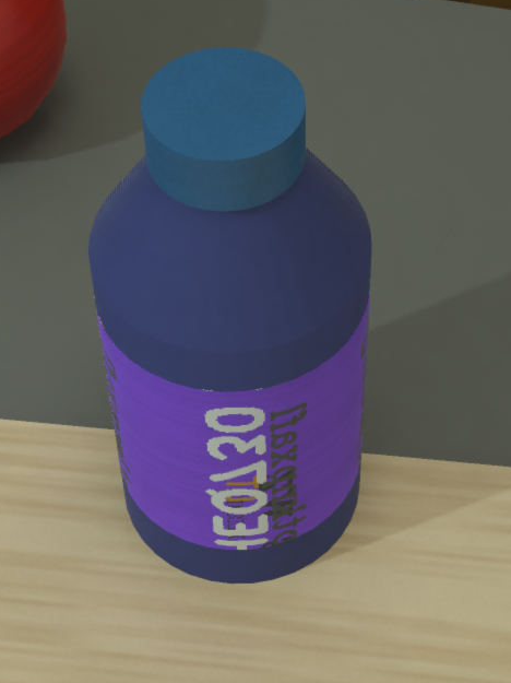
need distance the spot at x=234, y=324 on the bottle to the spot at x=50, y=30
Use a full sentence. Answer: In the real scene, the spot at x=234, y=324 on the bottle and the spot at x=50, y=30 are separated by 16.4 cm, point to point.
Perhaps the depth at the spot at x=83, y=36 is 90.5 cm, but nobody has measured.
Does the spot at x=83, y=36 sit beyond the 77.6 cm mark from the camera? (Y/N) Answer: N
